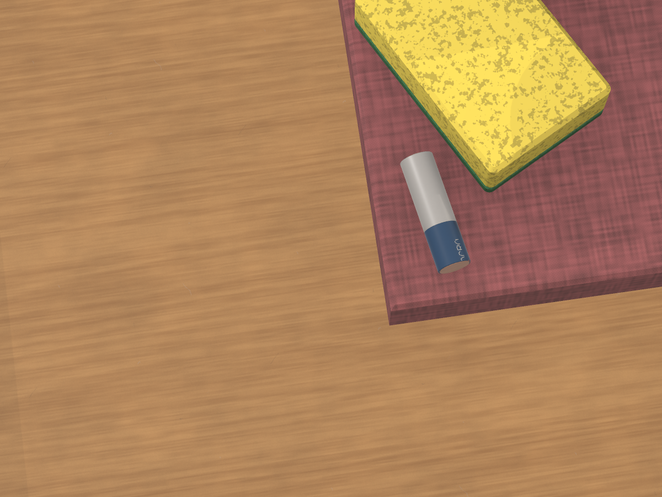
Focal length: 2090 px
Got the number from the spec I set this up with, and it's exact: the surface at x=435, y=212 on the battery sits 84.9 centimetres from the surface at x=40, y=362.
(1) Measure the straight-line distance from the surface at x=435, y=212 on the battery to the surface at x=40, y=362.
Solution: 84.9 centimetres.
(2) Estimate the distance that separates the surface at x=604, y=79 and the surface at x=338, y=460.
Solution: About 81.8 centimetres.
